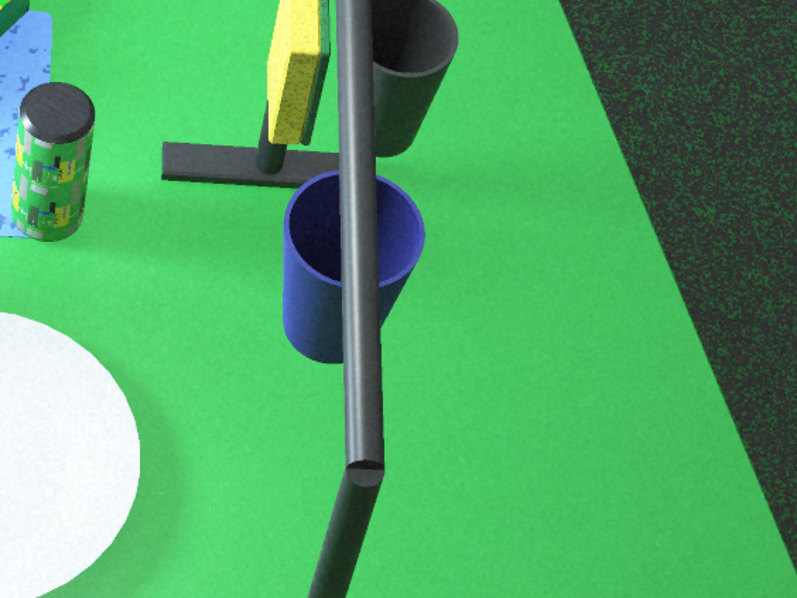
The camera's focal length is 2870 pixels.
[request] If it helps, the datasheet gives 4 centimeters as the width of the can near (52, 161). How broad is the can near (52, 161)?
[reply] 4 centimeters
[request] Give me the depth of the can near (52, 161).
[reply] 159 centimeters
